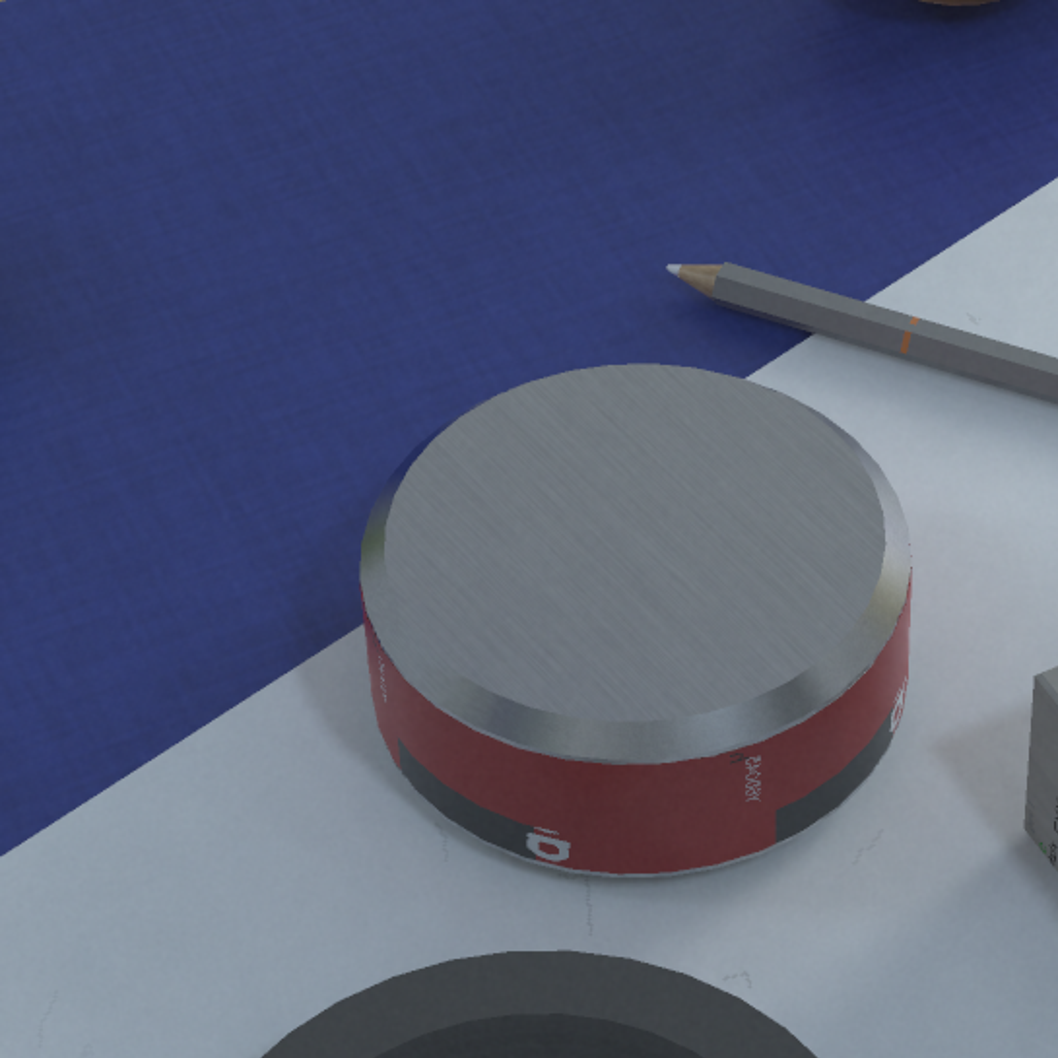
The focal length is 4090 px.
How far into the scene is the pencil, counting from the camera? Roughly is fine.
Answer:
69 cm
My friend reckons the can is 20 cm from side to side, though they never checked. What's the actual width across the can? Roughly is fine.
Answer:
8 cm
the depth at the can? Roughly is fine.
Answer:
62 cm
